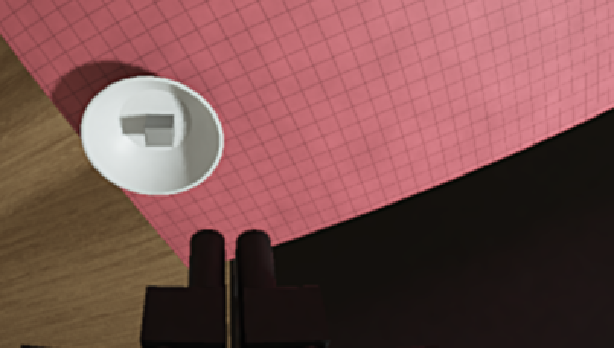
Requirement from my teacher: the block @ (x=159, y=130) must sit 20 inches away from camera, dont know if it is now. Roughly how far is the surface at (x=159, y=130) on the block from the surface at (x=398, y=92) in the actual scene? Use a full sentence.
Between the surface at (x=159, y=130) on the block and the surface at (x=398, y=92), the distance is 9.5 inches.
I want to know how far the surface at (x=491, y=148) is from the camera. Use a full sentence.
Relative to the camera, the surface at (x=491, y=148) sits at a depth of 21.4 inches.
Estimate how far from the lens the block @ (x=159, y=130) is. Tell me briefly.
Measured from the camera, the block @ (x=159, y=130) is 16.8 inches away.
